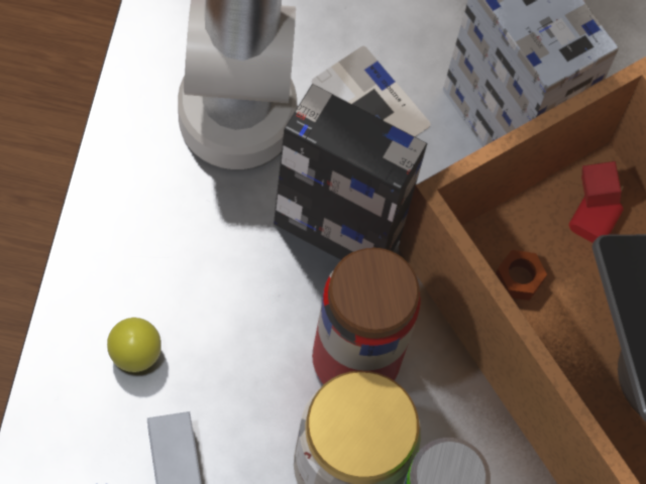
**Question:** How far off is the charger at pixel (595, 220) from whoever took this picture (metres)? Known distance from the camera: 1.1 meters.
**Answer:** 1.1 meters

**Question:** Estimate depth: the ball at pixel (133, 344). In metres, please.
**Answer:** ~1.04 meters

